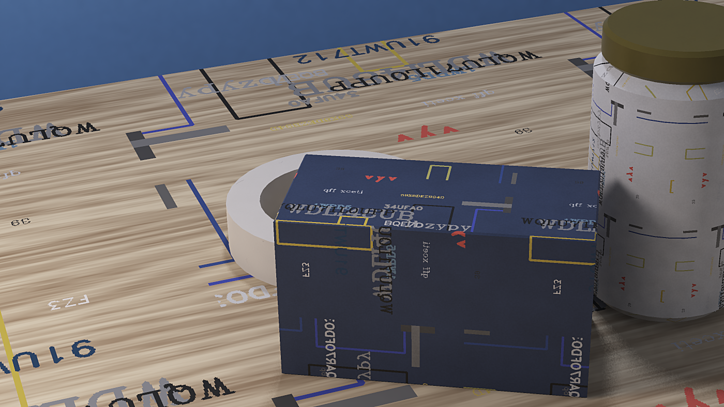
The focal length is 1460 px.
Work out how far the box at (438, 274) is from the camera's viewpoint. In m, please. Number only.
0.601
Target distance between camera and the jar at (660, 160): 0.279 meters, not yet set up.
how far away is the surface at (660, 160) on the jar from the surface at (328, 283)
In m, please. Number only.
0.152
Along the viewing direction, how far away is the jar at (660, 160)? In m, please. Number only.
0.626
